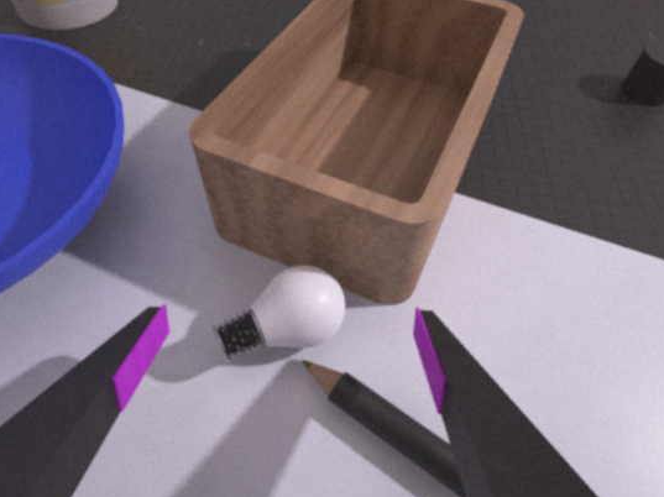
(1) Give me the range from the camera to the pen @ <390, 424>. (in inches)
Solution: 5.4 inches
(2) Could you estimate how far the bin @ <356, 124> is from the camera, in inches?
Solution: 9.2 inches
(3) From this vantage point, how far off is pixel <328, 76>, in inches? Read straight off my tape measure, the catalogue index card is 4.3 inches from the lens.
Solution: 9.4 inches
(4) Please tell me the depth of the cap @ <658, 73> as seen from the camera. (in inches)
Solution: 9.6 inches
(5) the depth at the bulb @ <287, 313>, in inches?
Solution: 5.7 inches
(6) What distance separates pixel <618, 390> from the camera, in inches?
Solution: 6.2 inches
